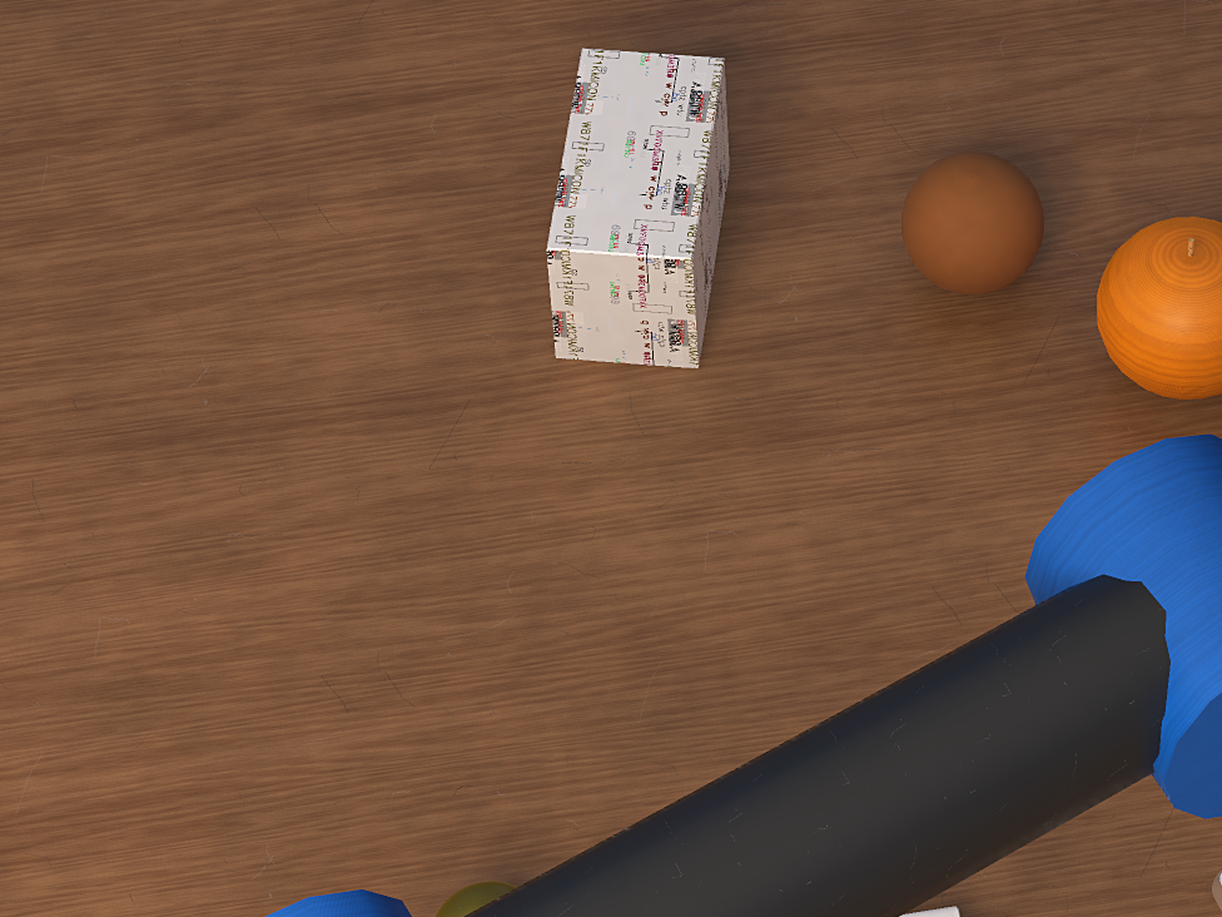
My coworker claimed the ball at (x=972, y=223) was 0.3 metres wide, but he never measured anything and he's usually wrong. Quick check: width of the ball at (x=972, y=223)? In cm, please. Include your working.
Distance from the camera ≈ 278.0 cm
Edges: (902, 222), (1043, 222)
Size in pixels = 1043 - 902 = 141 px
Focal length ≈ 6030 px
Physical size = distance from the camera · size in pixels / focal length = 278.0 · 141 / 6030 = 6.5 cm
